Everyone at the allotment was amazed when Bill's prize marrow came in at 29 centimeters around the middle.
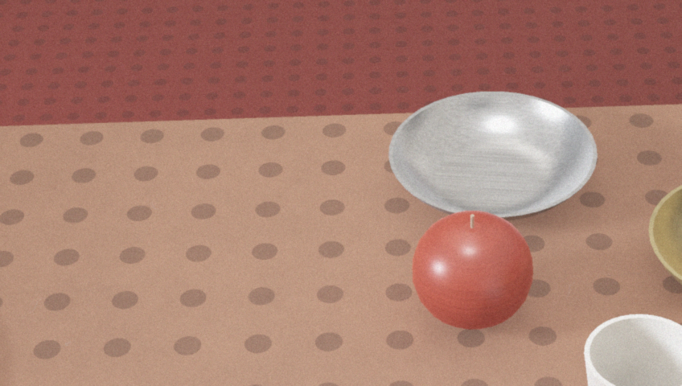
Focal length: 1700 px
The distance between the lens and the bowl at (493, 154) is 133.8 centimeters.
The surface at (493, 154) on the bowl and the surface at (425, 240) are 19.1 centimeters apart.
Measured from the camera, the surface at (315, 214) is 129.7 centimeters away.
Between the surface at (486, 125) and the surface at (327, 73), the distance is 125.5 centimeters.
